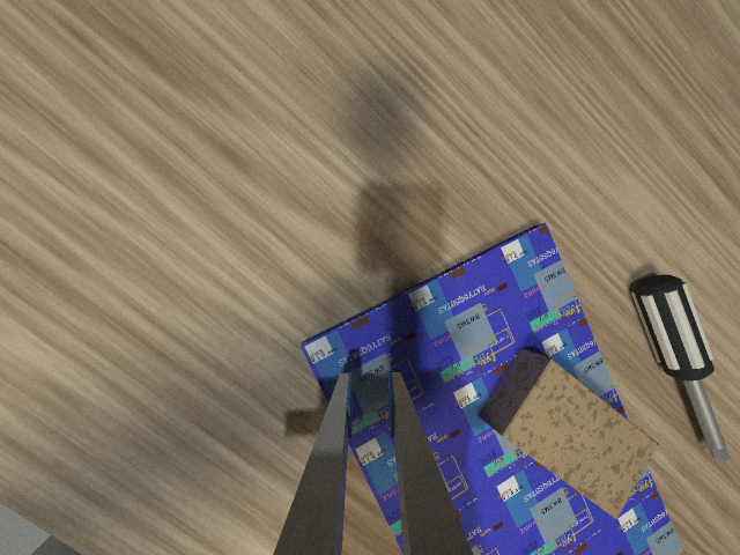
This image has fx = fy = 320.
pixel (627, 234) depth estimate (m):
0.21
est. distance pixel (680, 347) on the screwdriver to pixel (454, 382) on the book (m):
0.14
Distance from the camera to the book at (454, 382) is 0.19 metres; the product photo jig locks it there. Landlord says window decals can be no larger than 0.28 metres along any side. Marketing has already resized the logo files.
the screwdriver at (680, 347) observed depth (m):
0.21
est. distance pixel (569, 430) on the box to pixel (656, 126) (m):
0.22
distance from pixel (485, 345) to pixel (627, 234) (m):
0.14
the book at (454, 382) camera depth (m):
0.19
